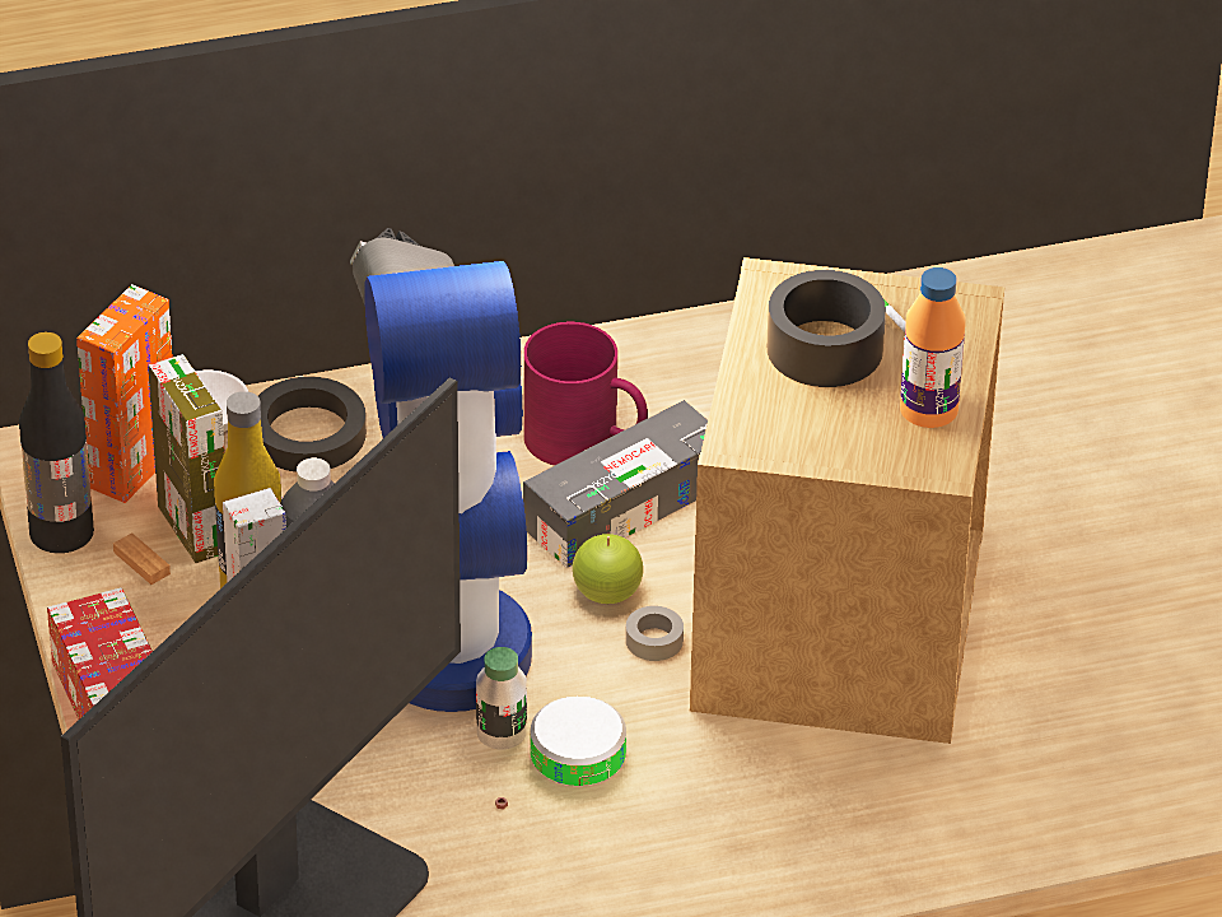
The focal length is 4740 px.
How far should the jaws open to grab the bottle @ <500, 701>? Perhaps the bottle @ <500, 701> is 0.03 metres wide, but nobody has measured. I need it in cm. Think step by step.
Distance ≈ 417.1 cm
Edges: (476, 697), (526, 697)
Apparent size = 526 - 476 = 50 px
Actual size = distance * apparent size / focal length = 417.1 * 50 / 4740 = 4.4 cm
